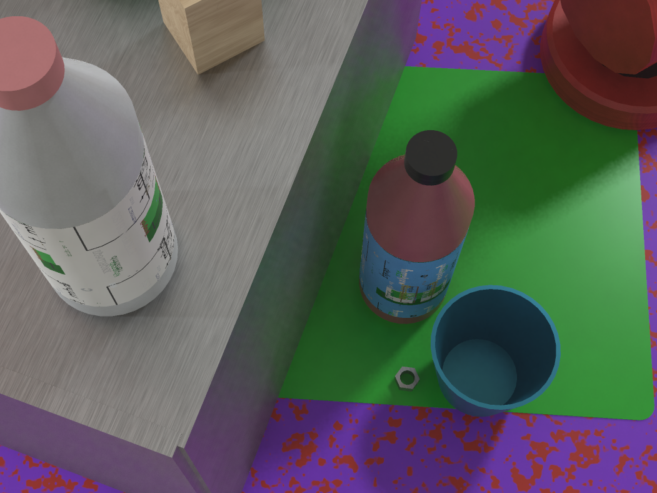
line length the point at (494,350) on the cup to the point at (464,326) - 37 mm
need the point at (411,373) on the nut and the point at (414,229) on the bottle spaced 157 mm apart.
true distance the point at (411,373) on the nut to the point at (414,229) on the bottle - 166 mm
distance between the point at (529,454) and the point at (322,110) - 337 mm
